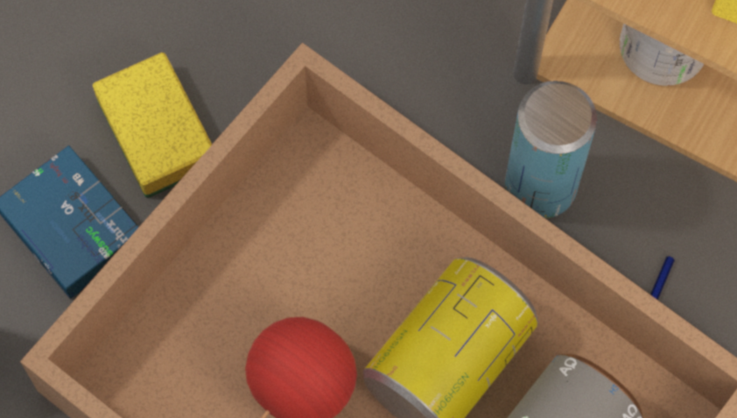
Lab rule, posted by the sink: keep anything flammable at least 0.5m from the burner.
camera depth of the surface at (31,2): 1.48m
